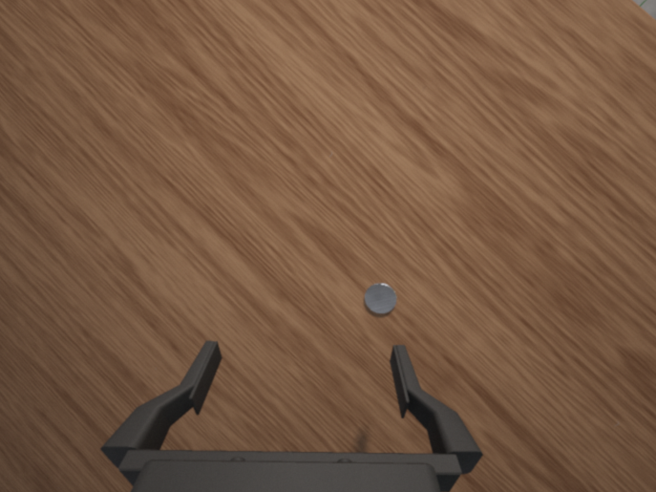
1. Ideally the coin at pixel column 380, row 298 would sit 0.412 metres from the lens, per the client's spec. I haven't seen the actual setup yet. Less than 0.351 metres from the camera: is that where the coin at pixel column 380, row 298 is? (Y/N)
Y
